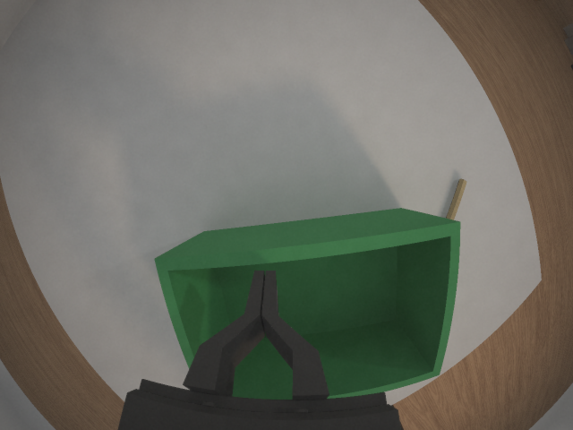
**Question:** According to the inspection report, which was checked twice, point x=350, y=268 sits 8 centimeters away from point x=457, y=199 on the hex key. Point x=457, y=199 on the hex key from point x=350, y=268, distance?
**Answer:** 8 centimeters.

